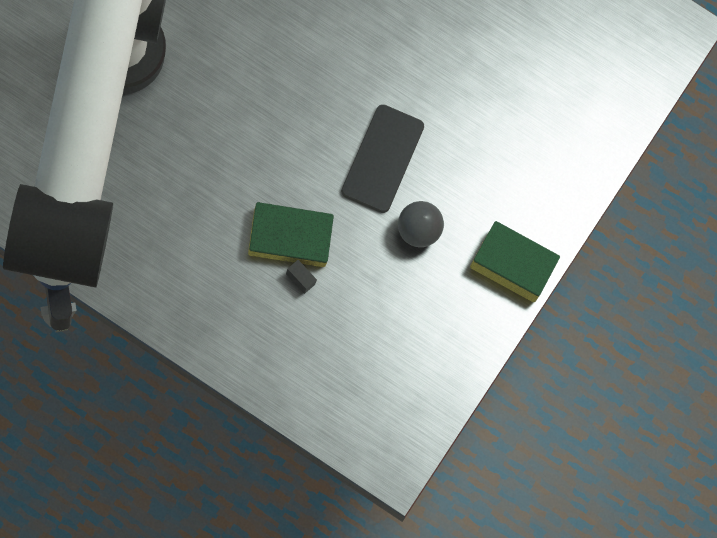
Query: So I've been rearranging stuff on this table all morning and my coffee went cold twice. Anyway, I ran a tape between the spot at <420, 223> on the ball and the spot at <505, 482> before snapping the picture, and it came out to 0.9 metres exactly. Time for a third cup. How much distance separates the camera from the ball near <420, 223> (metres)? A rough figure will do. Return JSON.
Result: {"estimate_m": 3.5}
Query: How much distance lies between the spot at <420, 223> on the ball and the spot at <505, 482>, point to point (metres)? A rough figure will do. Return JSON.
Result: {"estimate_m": 0.9}
